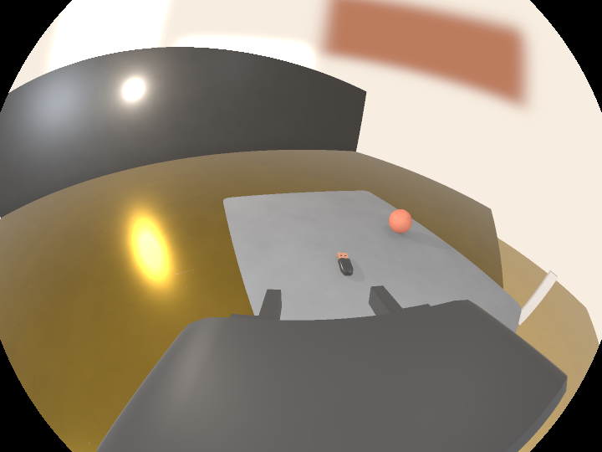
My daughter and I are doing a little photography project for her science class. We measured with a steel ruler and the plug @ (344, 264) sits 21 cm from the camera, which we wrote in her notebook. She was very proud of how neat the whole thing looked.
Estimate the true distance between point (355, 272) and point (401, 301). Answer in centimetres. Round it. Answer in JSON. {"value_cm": 6}
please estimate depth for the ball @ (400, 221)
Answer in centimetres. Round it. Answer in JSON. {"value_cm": 28}
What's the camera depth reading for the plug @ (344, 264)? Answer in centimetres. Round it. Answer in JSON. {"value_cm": 21}
